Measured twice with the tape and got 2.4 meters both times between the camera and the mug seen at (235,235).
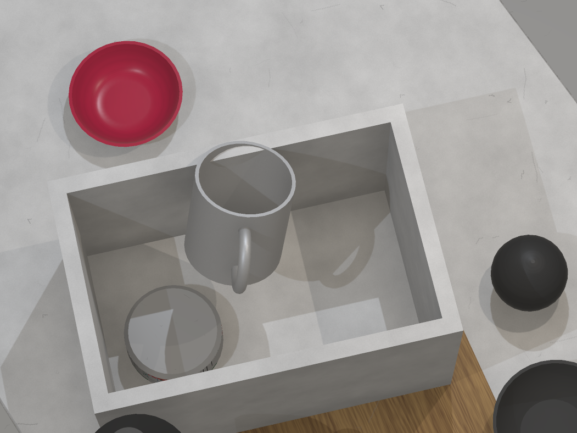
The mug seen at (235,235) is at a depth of 2.4 meters.
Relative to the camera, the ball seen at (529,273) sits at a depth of 2.55 meters.
